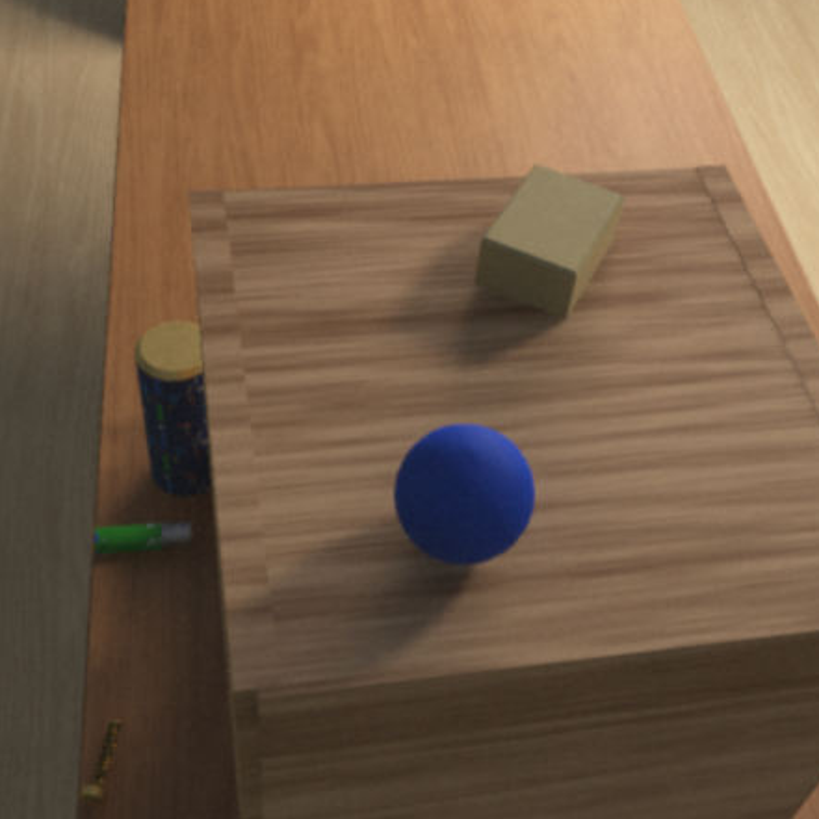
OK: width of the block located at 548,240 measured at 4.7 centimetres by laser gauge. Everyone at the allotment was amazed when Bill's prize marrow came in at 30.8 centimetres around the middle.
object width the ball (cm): 4.7
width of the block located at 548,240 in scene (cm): 4.7
